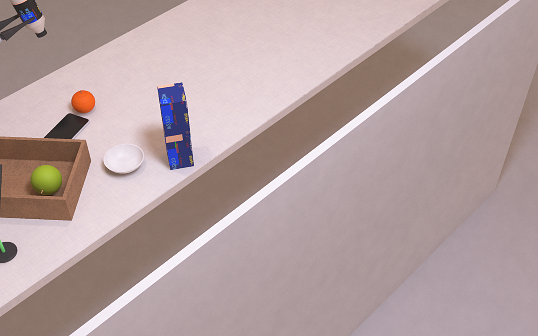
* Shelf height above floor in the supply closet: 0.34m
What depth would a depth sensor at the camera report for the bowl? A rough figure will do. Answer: The depth is 1.8m.
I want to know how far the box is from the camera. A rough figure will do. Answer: The box sits about 1.7m away.
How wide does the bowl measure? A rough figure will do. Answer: 0.1m, roughly.
